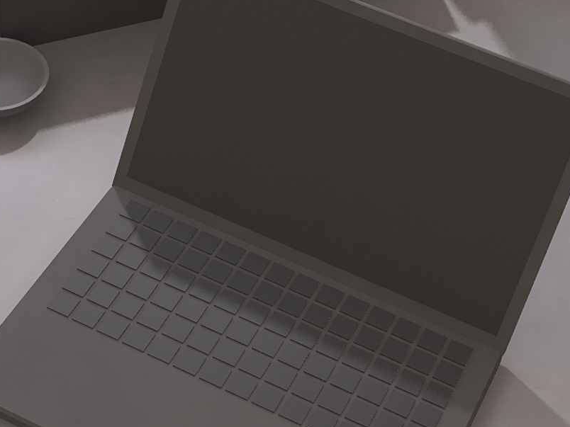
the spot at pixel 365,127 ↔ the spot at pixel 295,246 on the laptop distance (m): 0.099
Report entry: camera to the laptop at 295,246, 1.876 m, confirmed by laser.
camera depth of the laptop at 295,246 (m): 1.876
